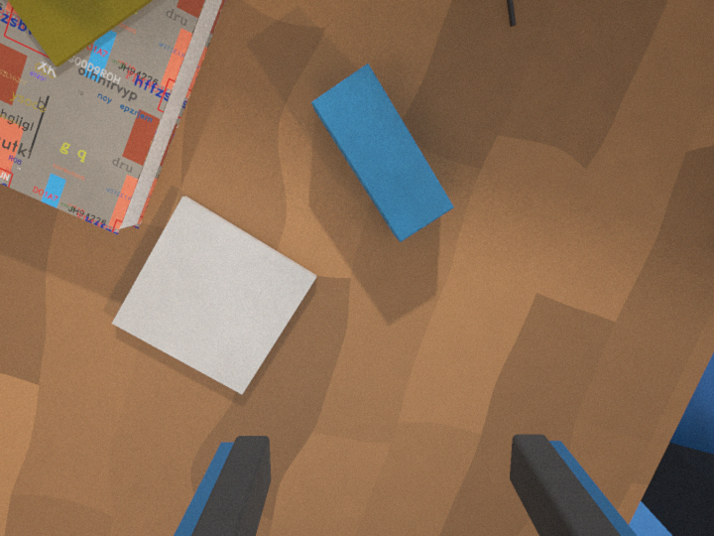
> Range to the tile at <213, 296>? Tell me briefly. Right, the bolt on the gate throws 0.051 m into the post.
0.261 m or so.
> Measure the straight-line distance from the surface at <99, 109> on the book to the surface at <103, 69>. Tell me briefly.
About 0.019 m.
